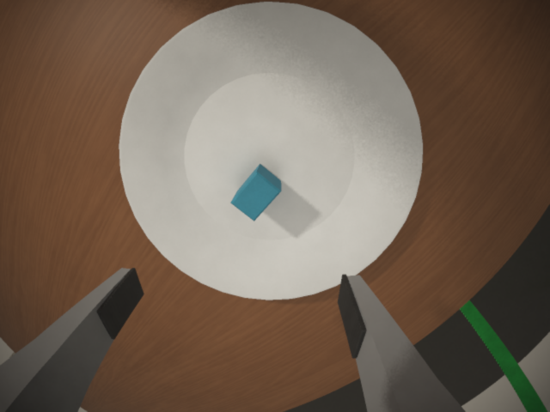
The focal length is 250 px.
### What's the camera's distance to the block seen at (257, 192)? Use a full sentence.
The camera depth at the block seen at (257, 192) is 160 mm.

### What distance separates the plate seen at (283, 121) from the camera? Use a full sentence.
The depth of the plate seen at (283, 121) is 172 mm.

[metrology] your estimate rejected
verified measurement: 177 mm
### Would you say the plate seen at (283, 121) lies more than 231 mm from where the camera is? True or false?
false

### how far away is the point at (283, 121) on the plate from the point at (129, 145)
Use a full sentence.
The straight-line distance between the point at (283, 121) on the plate and the point at (129, 145) is 122 mm.

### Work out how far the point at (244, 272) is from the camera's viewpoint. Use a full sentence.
The point at (244, 272) is at a depth of 210 mm.

